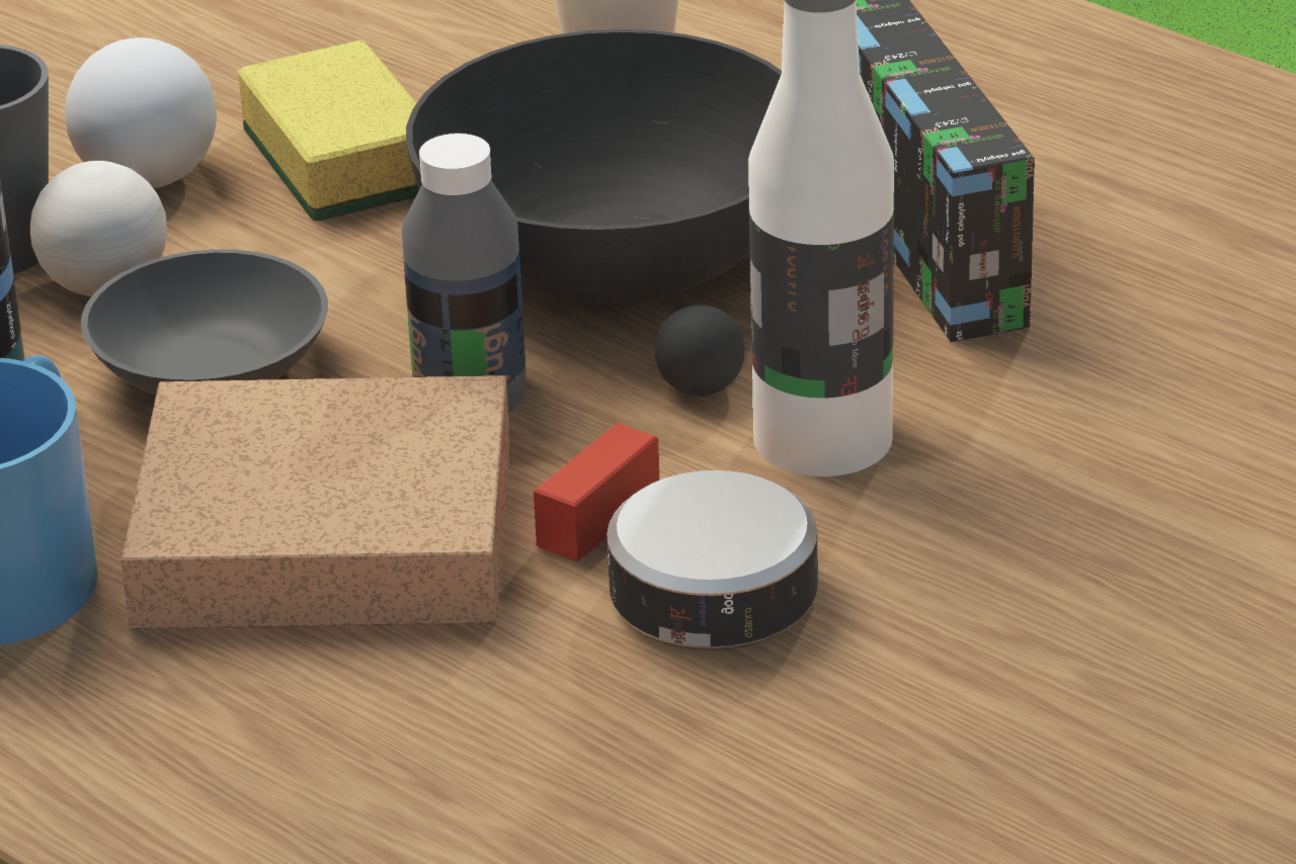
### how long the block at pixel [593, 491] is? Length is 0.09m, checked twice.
0.09m.

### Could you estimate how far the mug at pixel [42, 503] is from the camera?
2.09m.

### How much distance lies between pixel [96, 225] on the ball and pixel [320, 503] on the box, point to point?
0.31m.

